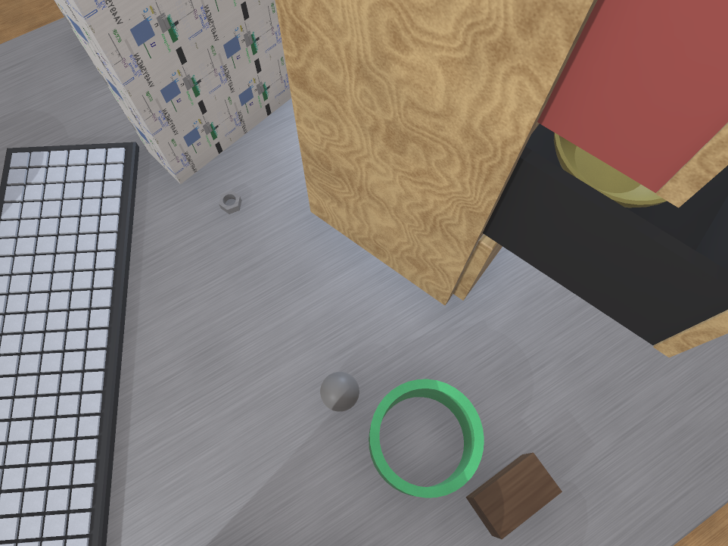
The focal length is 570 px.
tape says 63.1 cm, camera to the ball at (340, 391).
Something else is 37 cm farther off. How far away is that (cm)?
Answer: 100.1 cm
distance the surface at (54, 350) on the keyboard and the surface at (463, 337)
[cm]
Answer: 48.2 cm
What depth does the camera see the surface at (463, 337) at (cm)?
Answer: 69.9 cm
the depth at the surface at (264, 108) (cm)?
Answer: 78.7 cm
